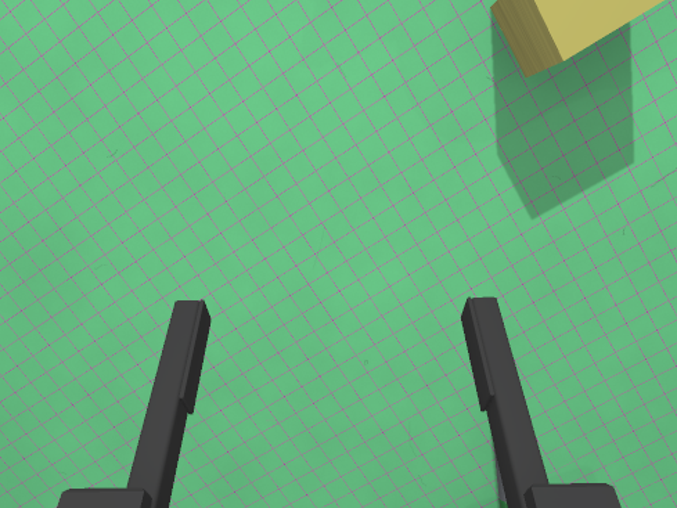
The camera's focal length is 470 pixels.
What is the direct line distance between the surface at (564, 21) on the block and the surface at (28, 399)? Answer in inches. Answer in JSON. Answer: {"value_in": 12.5}
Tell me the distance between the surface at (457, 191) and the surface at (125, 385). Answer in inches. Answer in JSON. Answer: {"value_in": 8}
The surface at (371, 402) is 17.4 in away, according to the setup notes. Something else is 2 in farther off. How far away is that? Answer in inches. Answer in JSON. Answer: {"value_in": 19.4}
